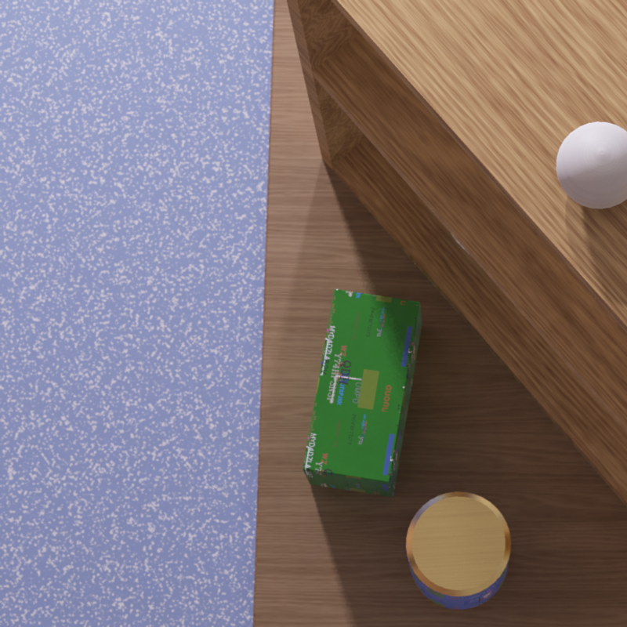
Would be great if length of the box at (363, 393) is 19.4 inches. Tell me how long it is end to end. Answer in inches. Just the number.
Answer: 5.7
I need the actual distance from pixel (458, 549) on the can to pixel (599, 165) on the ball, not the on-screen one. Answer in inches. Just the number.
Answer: 16.9
